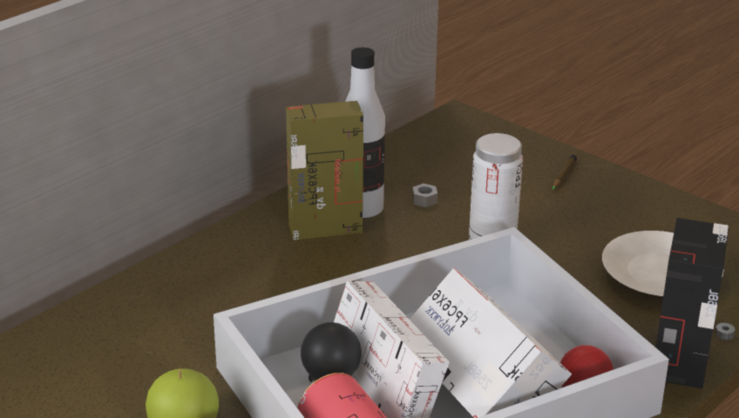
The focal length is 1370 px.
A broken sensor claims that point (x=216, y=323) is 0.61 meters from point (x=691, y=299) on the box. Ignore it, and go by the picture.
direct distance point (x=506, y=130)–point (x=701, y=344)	0.64 meters
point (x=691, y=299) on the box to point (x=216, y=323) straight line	0.52 meters
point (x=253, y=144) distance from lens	1.91 meters
